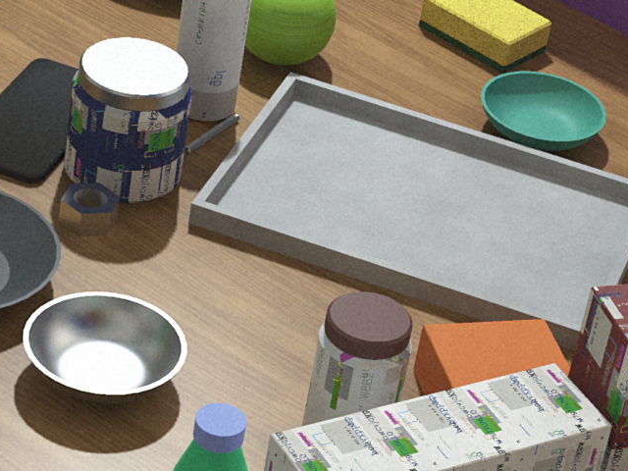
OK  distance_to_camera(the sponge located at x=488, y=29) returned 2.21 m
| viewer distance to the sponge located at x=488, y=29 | 2.21 m |
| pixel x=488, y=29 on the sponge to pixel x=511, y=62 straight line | 0.04 m |
